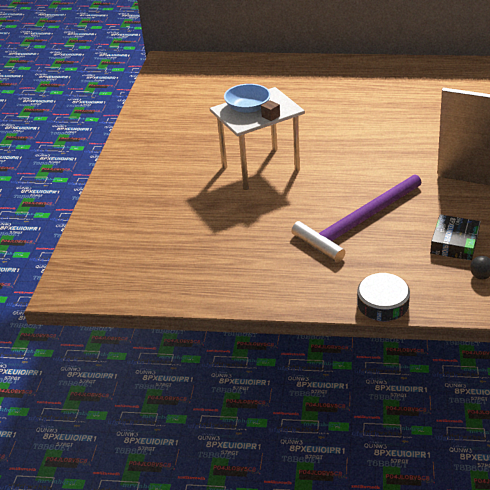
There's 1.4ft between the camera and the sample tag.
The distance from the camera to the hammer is 5ft.
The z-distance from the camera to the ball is 4.6ft.
